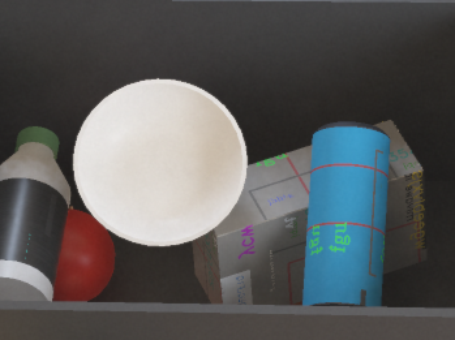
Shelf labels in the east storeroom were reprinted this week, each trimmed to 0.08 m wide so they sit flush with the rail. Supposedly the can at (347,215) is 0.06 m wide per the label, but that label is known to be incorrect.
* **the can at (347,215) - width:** 0.05 m
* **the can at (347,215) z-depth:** 2.8 m
